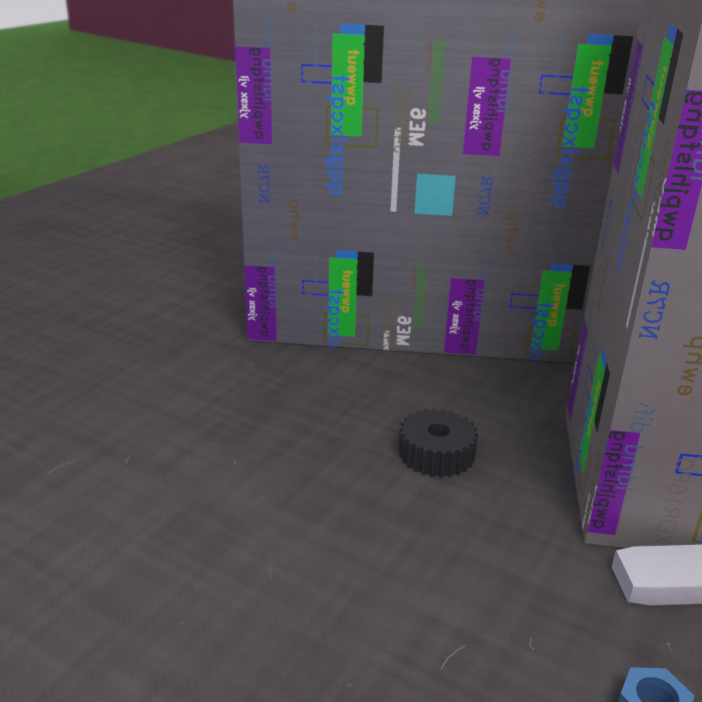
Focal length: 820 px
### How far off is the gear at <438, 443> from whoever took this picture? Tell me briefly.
292mm.

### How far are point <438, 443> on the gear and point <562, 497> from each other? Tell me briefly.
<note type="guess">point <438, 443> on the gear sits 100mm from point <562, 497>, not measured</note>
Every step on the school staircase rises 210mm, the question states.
Roughly 47mm in a straight line.

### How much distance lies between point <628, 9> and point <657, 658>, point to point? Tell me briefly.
About 217mm.

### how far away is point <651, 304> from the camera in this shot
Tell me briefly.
Looks like 221mm.

